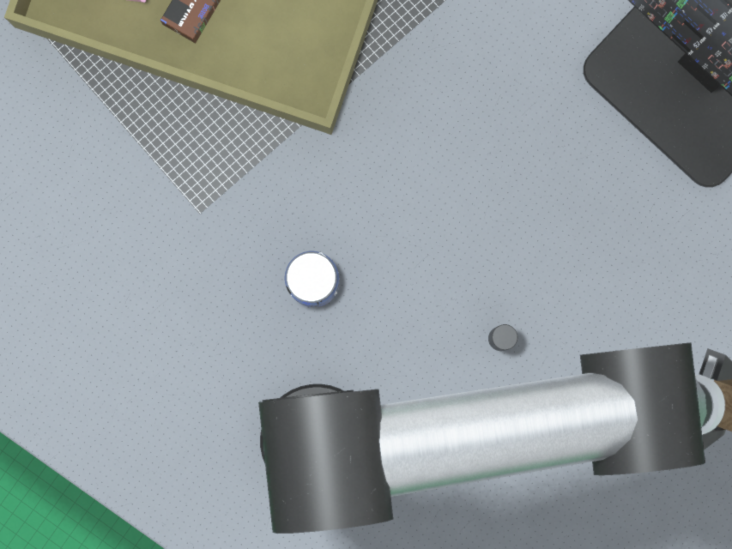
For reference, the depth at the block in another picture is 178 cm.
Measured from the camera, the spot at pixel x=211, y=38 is 267 cm away.
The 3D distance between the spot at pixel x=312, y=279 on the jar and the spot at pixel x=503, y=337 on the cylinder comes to 23 cm.
